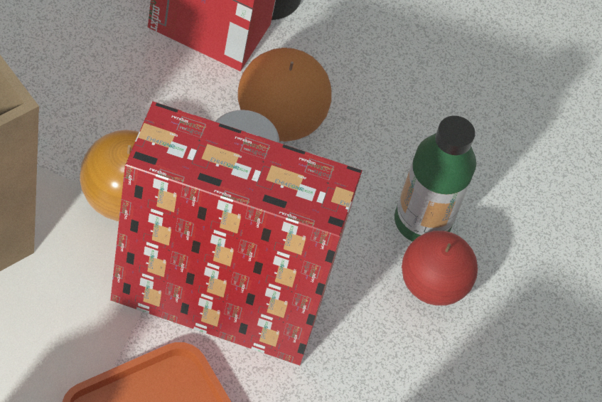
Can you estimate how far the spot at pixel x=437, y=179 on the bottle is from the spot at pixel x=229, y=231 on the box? 0.22 m
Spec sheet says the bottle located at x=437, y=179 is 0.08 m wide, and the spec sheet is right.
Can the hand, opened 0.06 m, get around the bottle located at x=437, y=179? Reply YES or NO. NO
